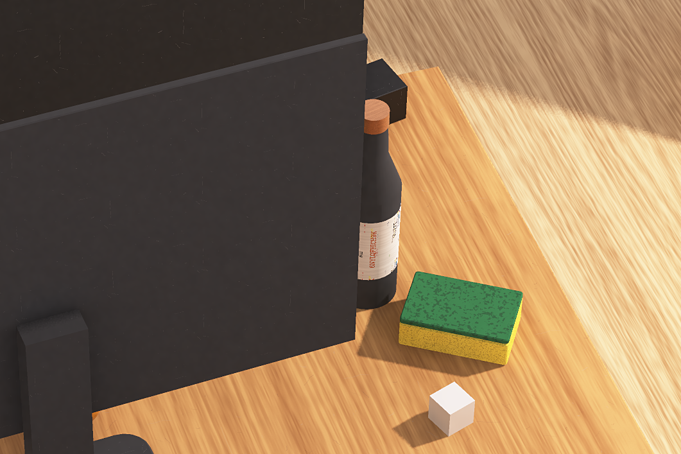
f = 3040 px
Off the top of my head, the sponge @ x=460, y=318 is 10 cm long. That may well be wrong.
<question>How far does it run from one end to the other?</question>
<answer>11 cm</answer>
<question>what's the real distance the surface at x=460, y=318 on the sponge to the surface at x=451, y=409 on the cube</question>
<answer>11 cm</answer>
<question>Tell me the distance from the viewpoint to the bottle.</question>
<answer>285 cm</answer>
